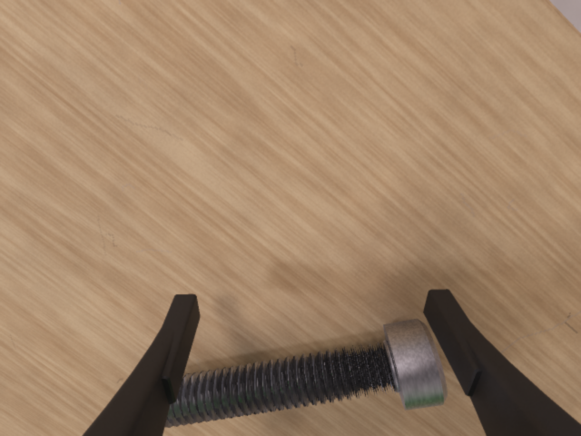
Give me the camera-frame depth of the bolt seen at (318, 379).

0.129 m

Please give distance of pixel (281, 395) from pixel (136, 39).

0.142 m

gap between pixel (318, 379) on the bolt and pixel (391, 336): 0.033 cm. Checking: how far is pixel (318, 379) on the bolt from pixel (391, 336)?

0.033 cm can't be right. It looks like about 0.033 m.

